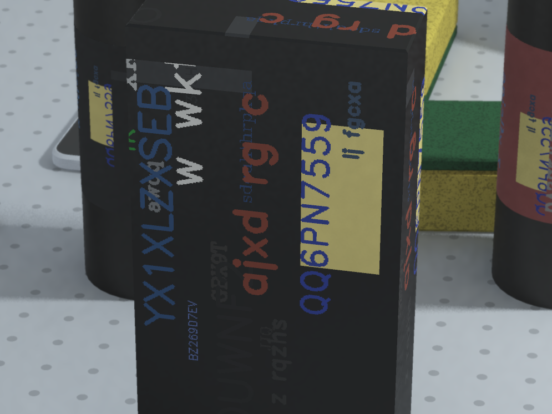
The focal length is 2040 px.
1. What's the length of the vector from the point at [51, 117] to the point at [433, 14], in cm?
20.2
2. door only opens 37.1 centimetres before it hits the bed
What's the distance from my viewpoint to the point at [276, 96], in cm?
63.9
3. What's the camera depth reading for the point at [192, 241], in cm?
67
